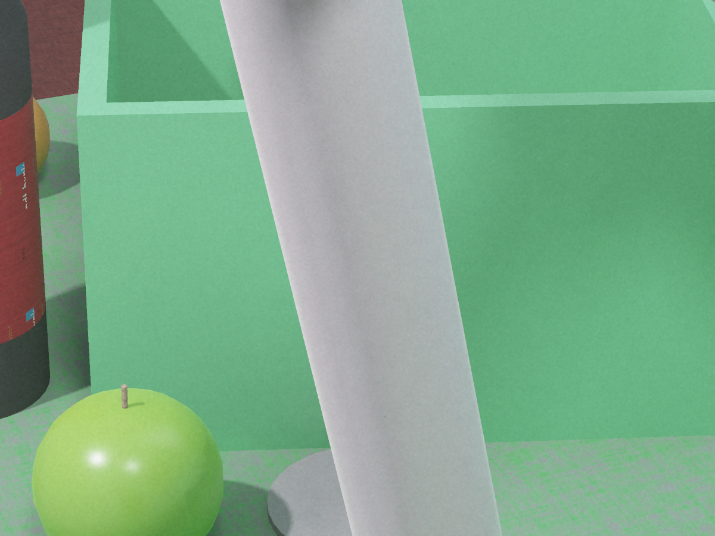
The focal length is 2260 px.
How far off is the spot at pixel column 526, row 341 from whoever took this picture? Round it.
101 centimeters

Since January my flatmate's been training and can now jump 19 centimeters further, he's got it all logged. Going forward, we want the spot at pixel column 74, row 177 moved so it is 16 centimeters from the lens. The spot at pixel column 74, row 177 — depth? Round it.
127 centimeters

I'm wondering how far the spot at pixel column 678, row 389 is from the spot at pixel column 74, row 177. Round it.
40 centimeters

